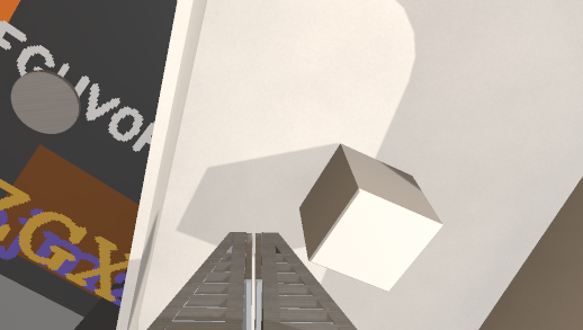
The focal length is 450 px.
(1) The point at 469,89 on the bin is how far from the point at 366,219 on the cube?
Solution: 49 millimeters
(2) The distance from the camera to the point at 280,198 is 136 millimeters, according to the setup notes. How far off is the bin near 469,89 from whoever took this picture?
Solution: 124 millimeters
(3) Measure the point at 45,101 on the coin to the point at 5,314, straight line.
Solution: 87 millimeters
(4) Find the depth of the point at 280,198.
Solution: 136 millimeters
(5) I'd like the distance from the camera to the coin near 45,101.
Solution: 115 millimeters
